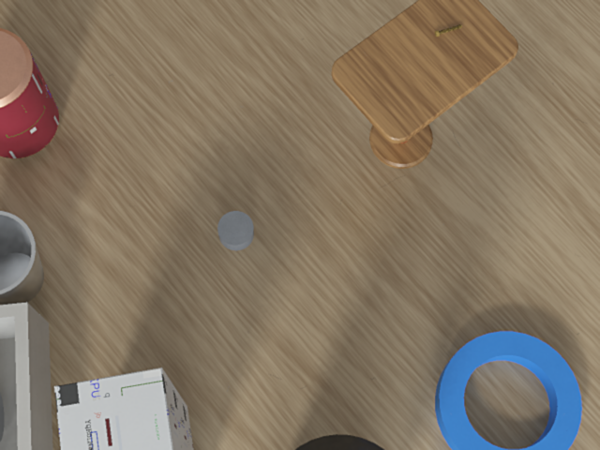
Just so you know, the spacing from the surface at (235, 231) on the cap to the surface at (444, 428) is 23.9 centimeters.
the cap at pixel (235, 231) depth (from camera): 84.5 centimeters
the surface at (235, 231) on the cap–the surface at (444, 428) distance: 23.9 centimeters
